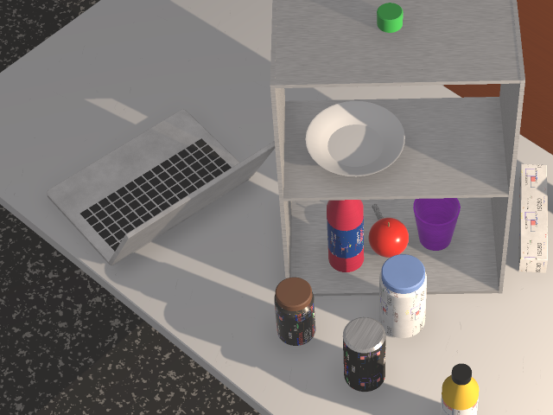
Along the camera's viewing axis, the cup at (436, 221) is 8.8 feet out.
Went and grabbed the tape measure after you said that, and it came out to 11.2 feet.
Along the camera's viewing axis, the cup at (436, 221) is 11.2 feet out.
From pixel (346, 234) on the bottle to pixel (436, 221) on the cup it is 0.8 feet.
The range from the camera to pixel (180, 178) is 11.6 feet.
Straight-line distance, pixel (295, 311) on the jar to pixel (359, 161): 1.1 feet.
